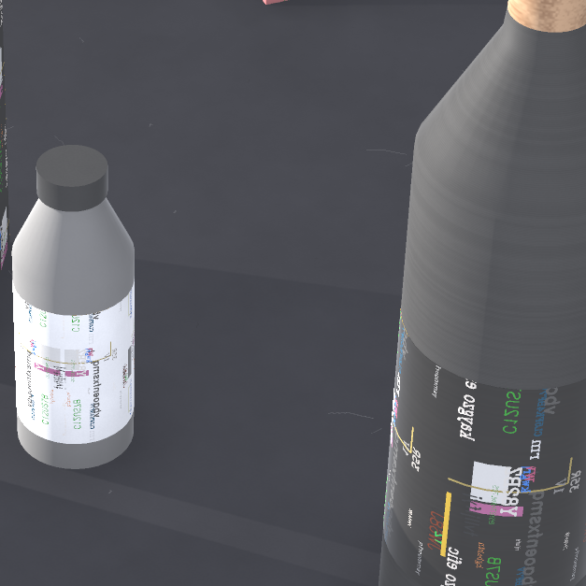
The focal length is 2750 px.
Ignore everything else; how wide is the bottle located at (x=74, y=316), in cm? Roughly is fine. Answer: 5
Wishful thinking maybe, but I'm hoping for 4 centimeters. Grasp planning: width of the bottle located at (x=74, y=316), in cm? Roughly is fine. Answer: 5
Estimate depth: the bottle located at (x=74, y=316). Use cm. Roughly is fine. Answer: 117
